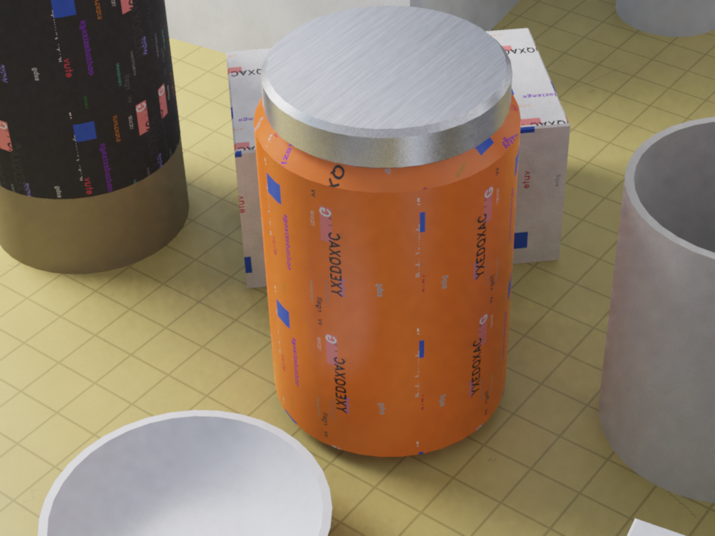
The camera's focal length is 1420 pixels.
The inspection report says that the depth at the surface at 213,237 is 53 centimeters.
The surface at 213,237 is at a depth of 53 centimeters.
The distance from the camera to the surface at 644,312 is 40 centimeters.
